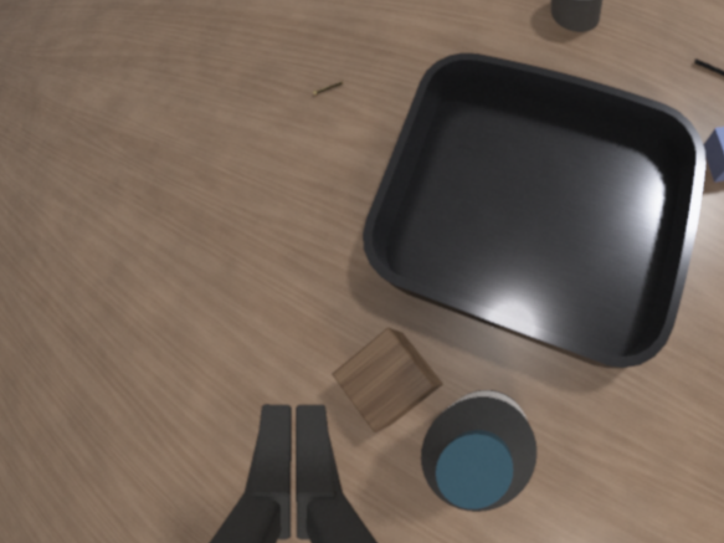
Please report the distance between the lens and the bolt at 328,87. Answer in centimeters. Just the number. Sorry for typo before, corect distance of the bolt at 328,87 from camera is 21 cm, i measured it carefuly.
21
